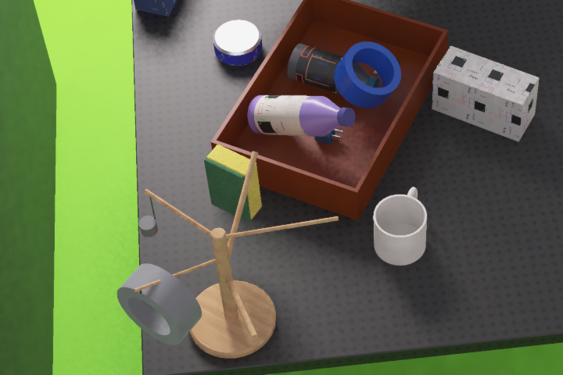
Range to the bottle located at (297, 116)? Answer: 2.35 m.
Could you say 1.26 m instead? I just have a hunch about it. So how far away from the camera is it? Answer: The depth is 2.35 m.
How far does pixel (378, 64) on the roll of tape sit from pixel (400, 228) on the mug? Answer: Around 0.31 m.
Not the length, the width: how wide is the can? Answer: Around 0.08 m across.
